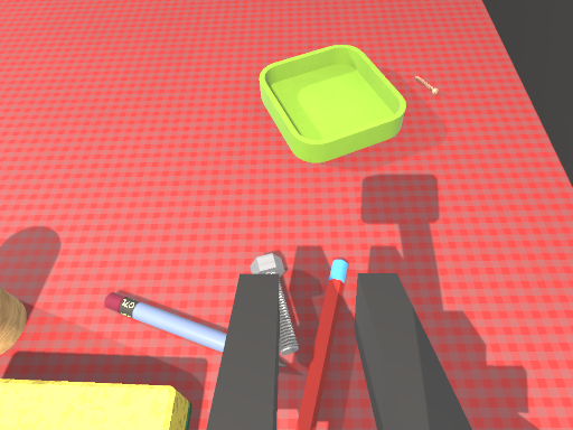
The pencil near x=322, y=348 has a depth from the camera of 208 mm.
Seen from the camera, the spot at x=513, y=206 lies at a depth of 261 mm.
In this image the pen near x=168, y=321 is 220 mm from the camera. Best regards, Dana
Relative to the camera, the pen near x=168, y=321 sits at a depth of 220 mm.
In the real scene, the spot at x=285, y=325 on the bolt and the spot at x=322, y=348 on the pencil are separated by 22 mm, point to point.
